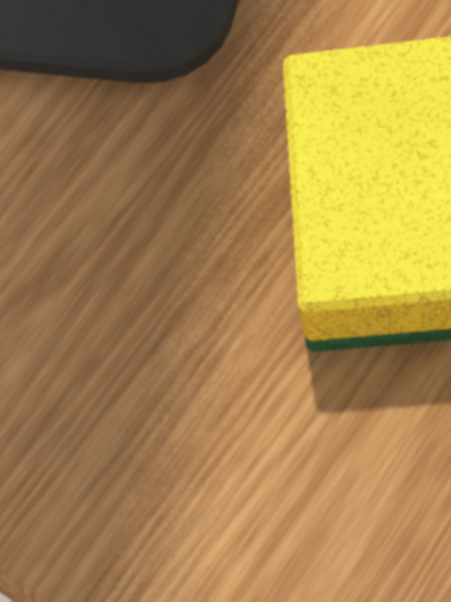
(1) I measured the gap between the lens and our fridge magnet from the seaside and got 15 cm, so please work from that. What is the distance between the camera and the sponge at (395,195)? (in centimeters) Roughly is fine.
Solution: 46 cm
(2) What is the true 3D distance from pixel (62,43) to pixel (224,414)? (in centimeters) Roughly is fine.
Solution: 14 cm
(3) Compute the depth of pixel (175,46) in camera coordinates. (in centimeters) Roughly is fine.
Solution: 51 cm
